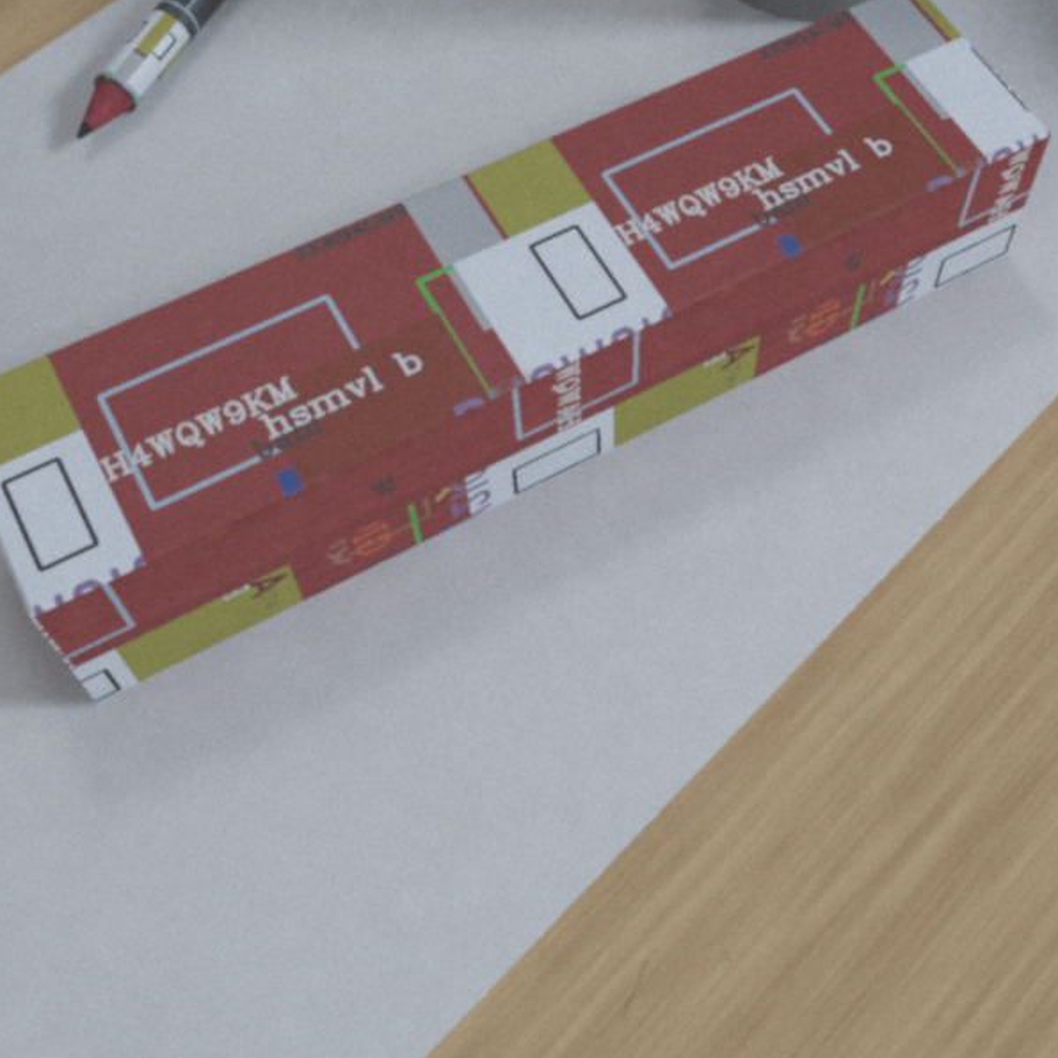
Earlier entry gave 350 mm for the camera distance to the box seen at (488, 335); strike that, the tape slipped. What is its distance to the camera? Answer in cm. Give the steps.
Actual span: about 5.9 cm
Edge pixels: (454, 178), (578, 465)
Span in the image = sqrt((578 - 454)^2 + (465 - 178)^2) = 313 px
Focal length: about 1590 px
Distance from the camera = focal length * actual span / span in the image = 1590 * 5.9 / 313 = 30.0 cm
